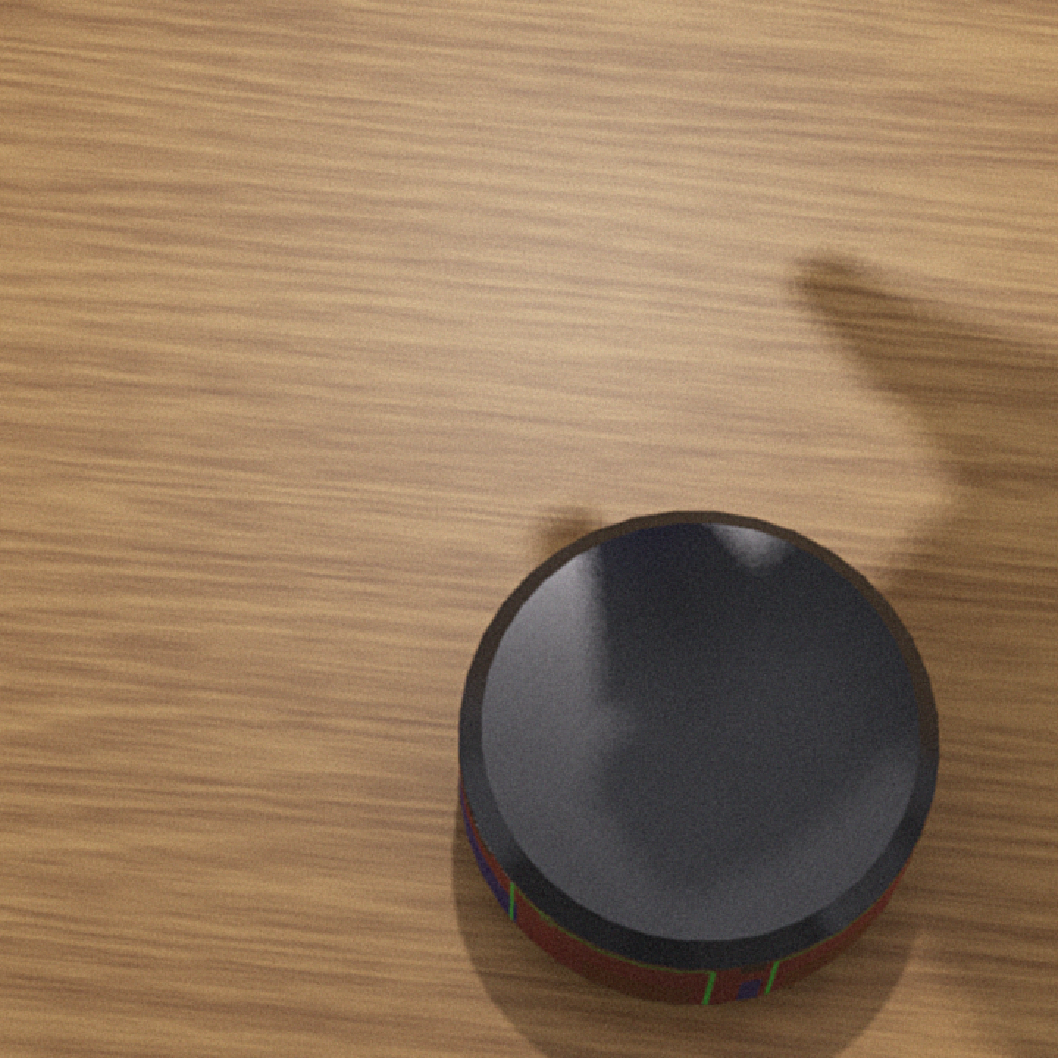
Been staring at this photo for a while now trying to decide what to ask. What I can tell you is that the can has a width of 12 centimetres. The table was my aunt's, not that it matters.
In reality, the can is 12 centimetres wide.
